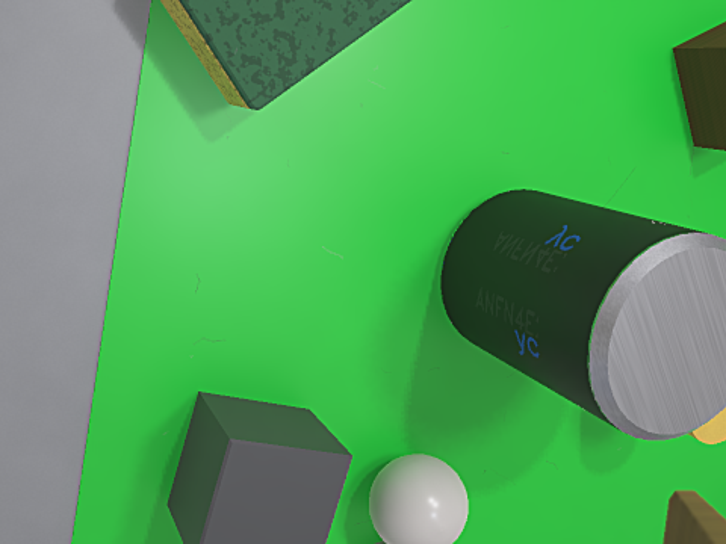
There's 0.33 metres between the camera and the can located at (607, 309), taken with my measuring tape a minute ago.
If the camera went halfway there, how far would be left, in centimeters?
16.5 centimeters
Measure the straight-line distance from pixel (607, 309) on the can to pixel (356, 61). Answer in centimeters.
15.9 centimeters
